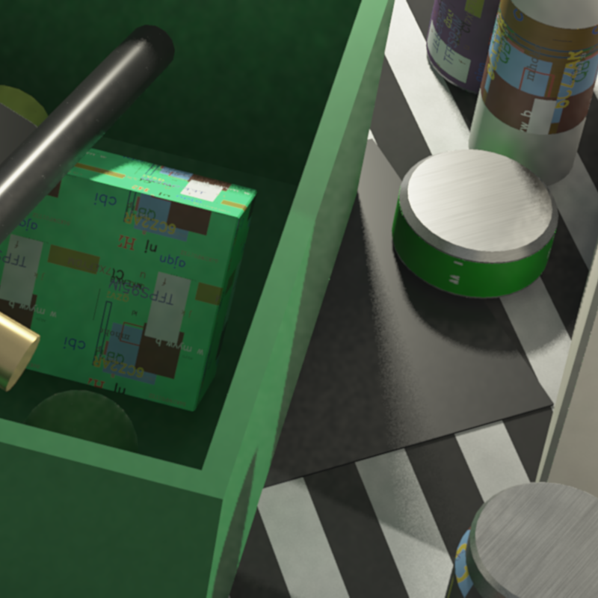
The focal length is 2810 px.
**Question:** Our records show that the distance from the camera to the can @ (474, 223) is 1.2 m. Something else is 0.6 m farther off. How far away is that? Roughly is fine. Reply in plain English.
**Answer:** That would be 1.8 m.

